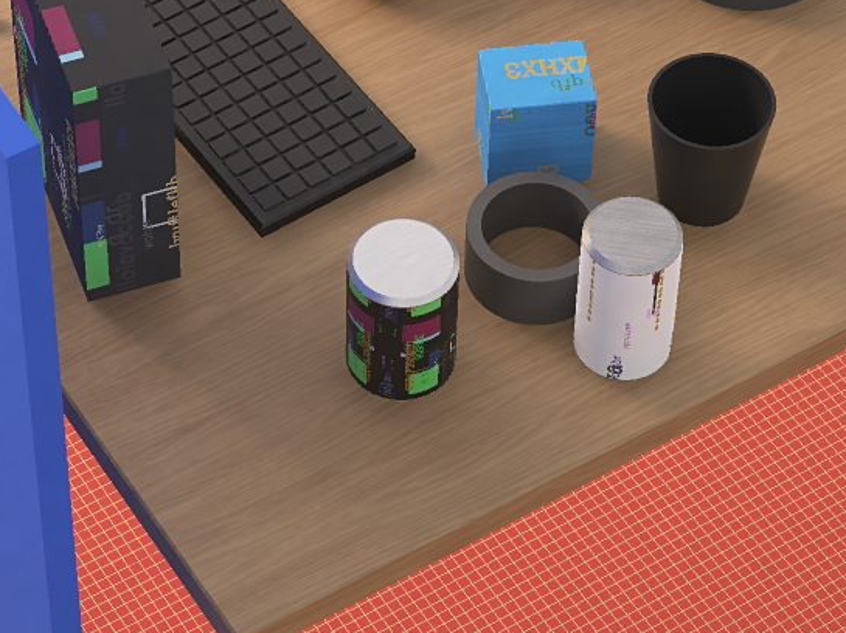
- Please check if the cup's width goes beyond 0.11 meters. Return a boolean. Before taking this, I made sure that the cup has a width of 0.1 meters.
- False
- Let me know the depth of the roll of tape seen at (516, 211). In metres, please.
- Roughly 3.43 meters
